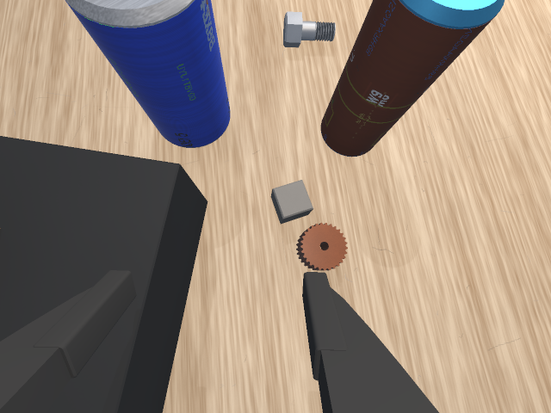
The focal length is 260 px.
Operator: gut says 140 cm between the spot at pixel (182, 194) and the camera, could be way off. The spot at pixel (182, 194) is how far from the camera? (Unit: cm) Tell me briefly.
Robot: Seen from the camera, the spot at pixel (182, 194) lies at a depth of 15 cm.
